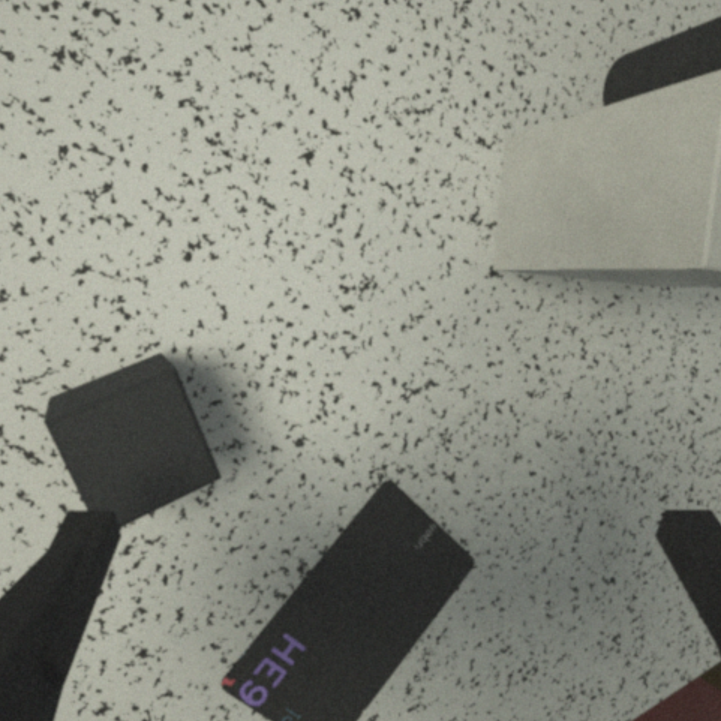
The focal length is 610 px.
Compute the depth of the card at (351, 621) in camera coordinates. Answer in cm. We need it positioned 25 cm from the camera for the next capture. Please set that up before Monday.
21.3
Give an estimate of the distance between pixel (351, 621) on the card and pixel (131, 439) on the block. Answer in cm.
11.2
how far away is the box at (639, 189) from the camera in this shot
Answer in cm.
16.3
